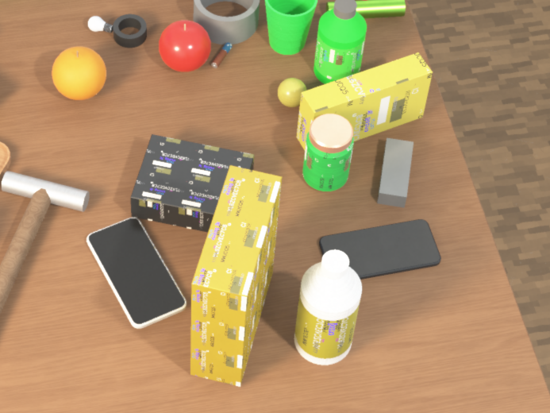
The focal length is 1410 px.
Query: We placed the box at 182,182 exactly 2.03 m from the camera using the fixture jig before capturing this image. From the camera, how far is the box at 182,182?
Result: 2.03 m
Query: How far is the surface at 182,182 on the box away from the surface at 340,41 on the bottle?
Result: approx. 0.33 m
